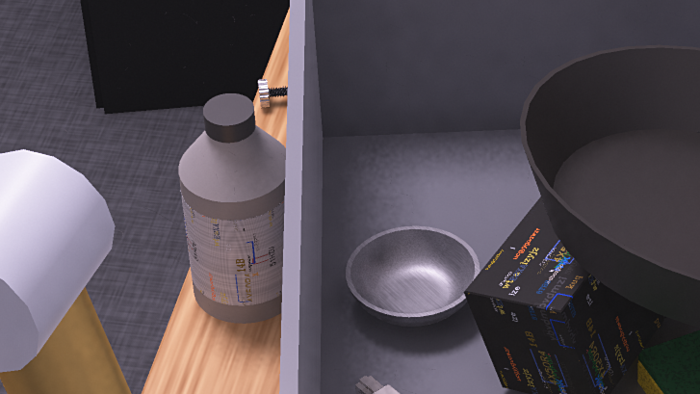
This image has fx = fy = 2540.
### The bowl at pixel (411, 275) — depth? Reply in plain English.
Somewhere near 1568 mm.

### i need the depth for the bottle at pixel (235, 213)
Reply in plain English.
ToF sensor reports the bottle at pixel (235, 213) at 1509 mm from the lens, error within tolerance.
Based on your figure, 1509 mm.

